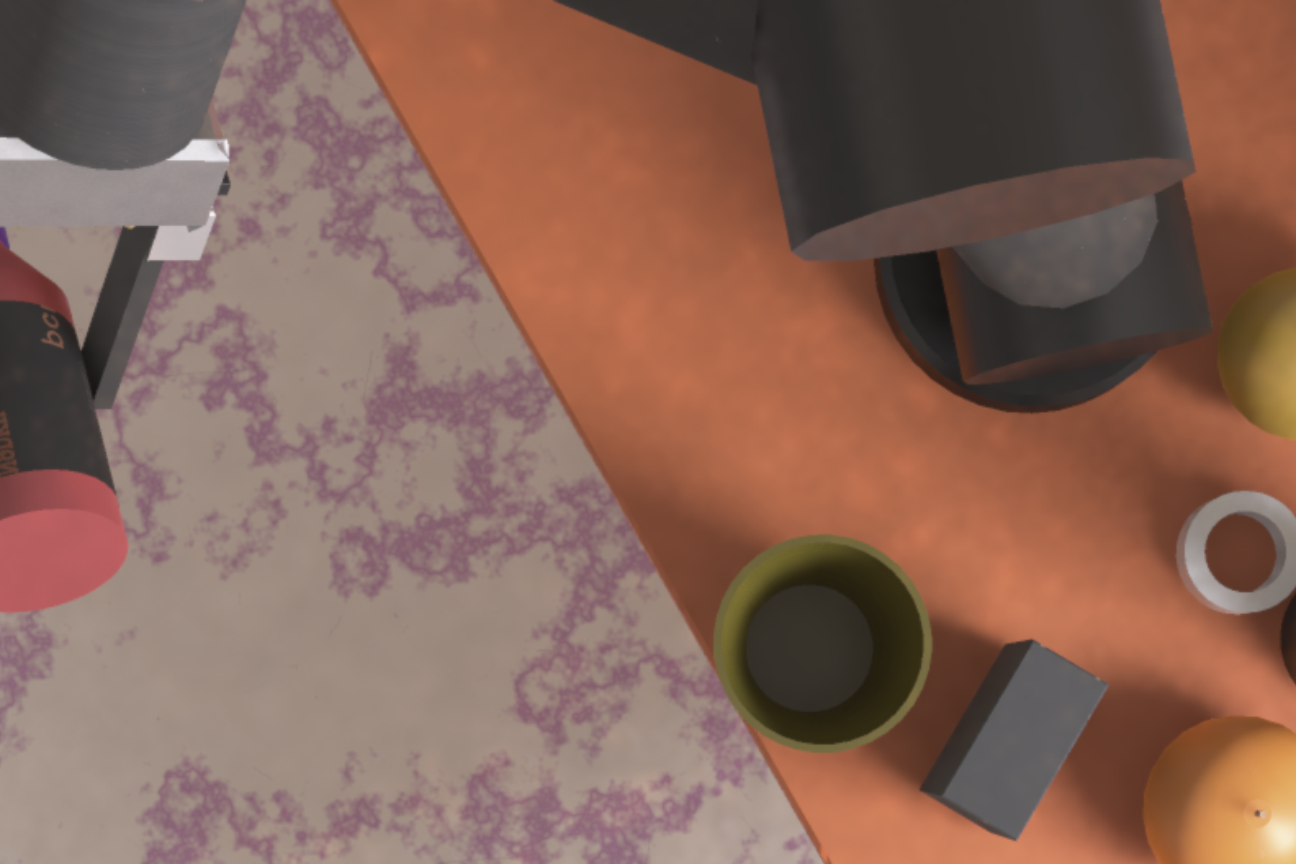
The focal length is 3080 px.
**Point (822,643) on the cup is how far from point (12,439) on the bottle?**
37.3 cm

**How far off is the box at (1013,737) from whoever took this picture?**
113.3 cm

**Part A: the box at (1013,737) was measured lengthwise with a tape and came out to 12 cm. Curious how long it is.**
12 cm

